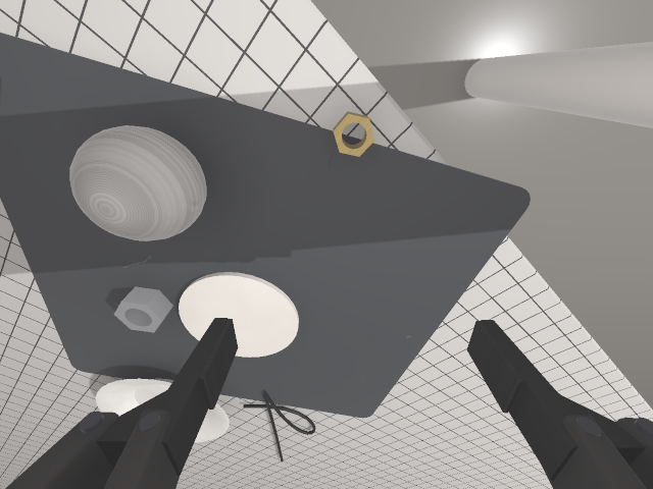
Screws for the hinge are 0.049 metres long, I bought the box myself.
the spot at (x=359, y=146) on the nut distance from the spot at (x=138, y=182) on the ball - 0.105 metres.
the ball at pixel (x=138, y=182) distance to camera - 0.113 metres.
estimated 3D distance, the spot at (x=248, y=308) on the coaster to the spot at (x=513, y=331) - 0.229 metres.
